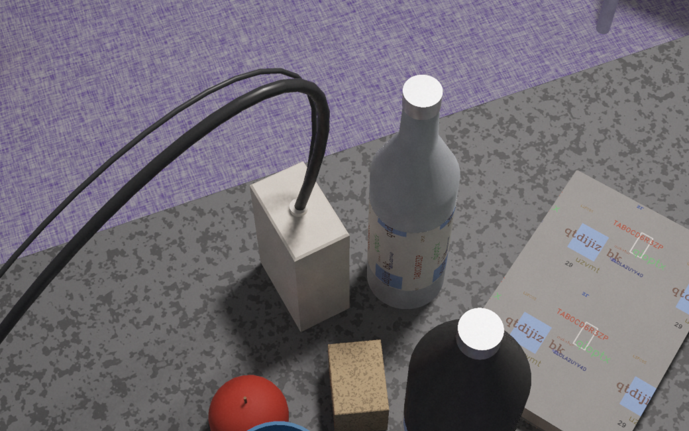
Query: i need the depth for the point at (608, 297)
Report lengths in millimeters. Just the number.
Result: 1068
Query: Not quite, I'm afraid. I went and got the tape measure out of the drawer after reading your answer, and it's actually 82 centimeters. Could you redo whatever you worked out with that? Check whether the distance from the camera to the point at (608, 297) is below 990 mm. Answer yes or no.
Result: yes
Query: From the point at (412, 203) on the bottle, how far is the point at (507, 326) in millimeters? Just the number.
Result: 149
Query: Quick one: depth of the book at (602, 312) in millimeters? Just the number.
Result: 814
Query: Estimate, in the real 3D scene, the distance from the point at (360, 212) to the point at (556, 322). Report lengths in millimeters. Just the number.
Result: 175
